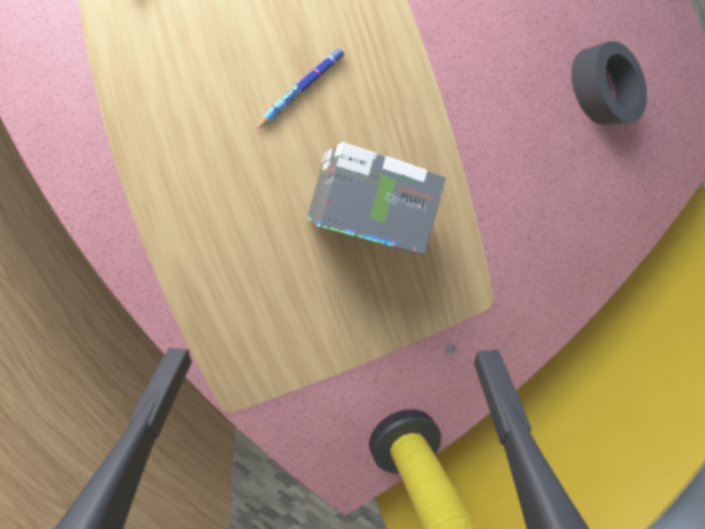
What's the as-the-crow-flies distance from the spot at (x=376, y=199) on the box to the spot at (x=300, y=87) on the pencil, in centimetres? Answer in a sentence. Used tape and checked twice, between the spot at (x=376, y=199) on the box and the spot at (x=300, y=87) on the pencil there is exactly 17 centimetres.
The direct distance between the spot at (x=376, y=199) on the box and the spot at (x=300, y=87) on the pencil works out to 17 centimetres.

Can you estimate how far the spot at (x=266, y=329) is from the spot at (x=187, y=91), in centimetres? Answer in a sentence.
The Euclidean distance from the spot at (x=187, y=91) to the spot at (x=266, y=329) measures 30 centimetres.

